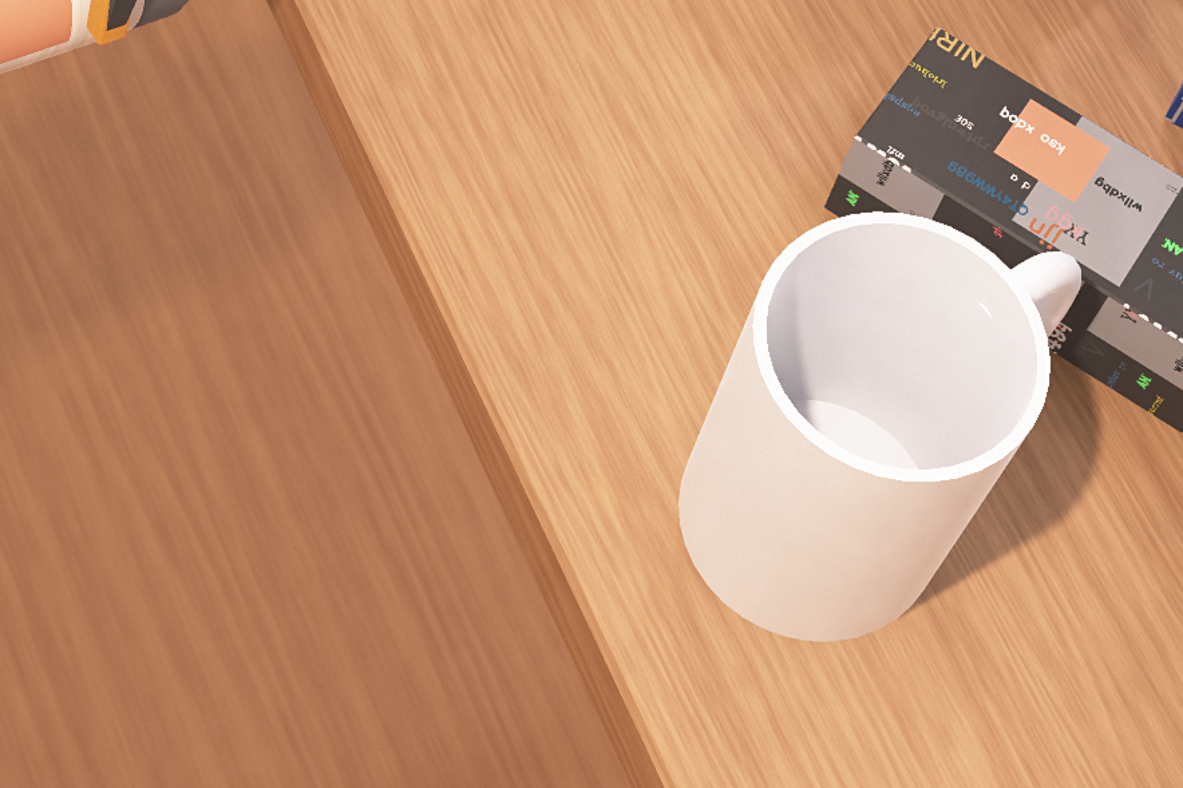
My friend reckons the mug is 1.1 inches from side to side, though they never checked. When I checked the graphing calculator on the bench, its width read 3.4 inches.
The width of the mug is 2.7 inches.
